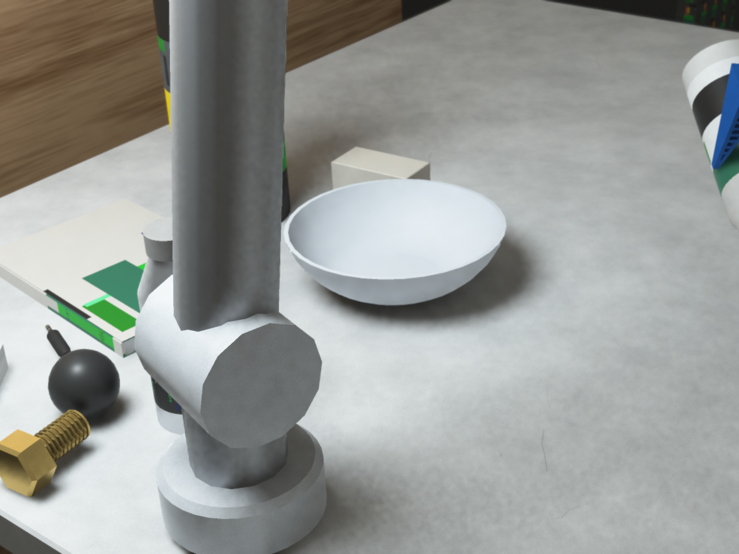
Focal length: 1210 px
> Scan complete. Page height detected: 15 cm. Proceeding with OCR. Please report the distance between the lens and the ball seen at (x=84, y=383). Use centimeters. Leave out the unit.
71.3
